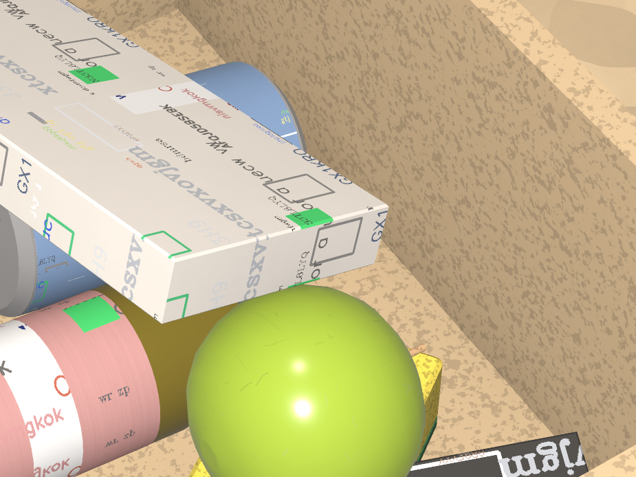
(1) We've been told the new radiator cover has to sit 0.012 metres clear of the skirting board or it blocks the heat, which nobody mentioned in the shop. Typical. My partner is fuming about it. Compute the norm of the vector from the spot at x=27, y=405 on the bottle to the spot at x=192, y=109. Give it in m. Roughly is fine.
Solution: 0.11
